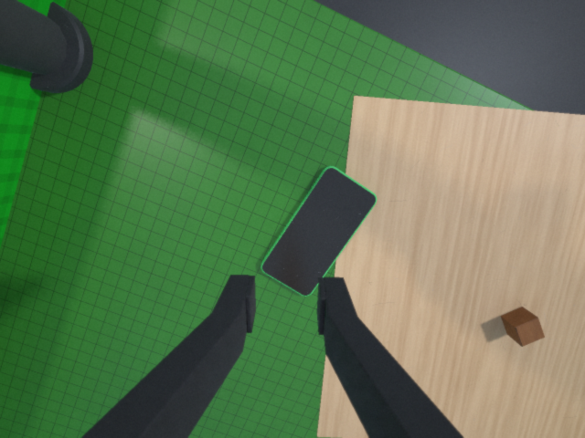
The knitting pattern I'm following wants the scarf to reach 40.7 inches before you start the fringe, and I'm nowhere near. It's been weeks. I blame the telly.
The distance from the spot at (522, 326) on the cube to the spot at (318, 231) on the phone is 11.1 inches.
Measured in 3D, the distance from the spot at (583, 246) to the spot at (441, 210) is 7.7 inches.
